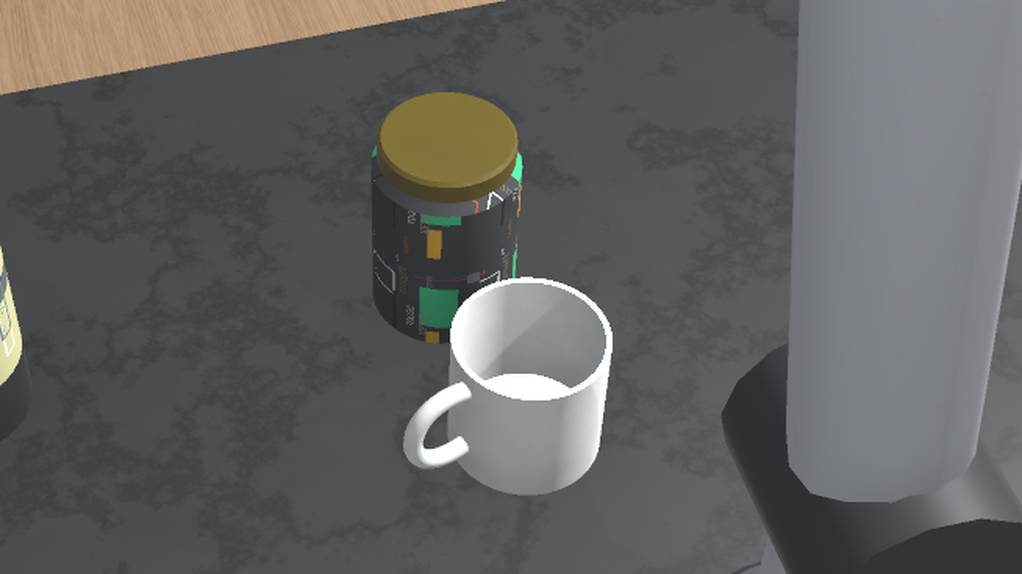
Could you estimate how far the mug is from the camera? 94.5 cm
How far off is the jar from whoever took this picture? 89.8 cm
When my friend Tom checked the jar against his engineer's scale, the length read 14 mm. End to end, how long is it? 14 mm can't be right. It looks like about 14.1 cm.
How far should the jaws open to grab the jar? 7.8 cm
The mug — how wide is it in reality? 8.2 cm
